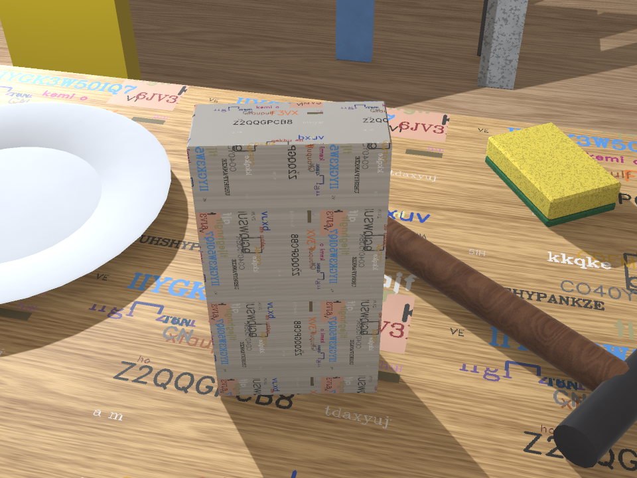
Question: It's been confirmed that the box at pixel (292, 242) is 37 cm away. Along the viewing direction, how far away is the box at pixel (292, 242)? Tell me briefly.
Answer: 37 cm from the camera.

